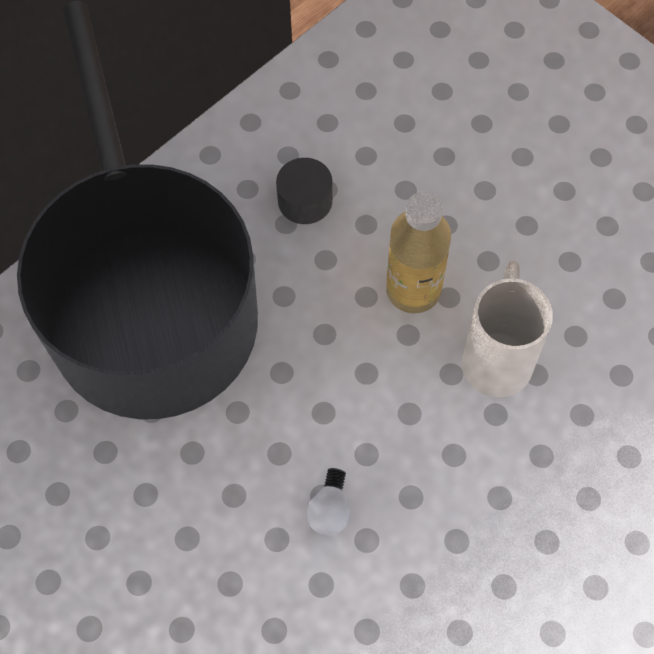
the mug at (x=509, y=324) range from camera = 1.098 m
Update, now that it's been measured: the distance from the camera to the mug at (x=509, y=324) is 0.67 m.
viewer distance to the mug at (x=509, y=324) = 0.67 m
